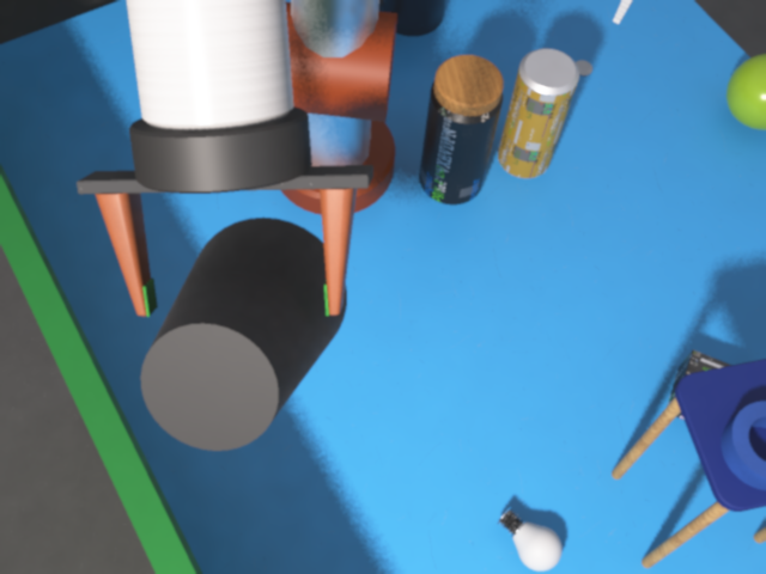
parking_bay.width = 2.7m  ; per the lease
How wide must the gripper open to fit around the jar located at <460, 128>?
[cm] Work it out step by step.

Distance: about 82.3 cm
Edges: (426, 125), (493, 134)
Apparent size = sqrt((493 - 426)^2 + (134 - 125)^2) = 68 px
Focal length: about 940 px
True size = distance * apparent size / focal length = 82.3 * 68 / 940 = 6.0 cm
